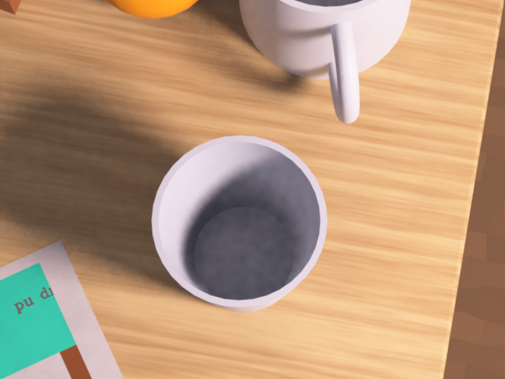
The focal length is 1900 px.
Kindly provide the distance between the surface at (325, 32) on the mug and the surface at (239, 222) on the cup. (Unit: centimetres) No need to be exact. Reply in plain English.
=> About 11 cm, straight-line.
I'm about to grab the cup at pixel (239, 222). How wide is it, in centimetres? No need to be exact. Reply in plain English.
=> Close to 8 cm.
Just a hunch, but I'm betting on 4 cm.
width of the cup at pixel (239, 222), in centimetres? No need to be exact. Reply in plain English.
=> I'd estimate 8 cm.
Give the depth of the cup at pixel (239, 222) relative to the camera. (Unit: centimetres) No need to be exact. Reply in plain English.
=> The depth is 92 cm.
